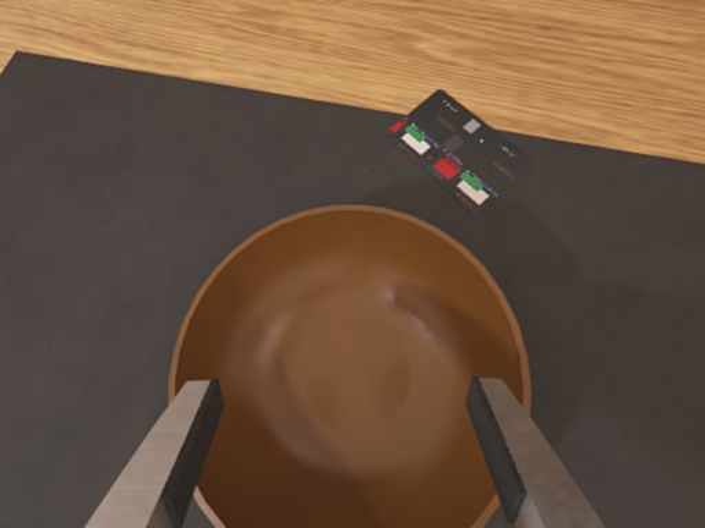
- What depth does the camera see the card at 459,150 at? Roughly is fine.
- 0.25 m
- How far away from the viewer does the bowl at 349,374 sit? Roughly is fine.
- 0.21 m
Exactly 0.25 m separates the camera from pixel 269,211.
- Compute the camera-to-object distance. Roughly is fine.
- 0.25 m
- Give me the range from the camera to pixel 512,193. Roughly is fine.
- 0.23 m
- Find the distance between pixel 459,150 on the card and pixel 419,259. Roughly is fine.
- 0.09 m
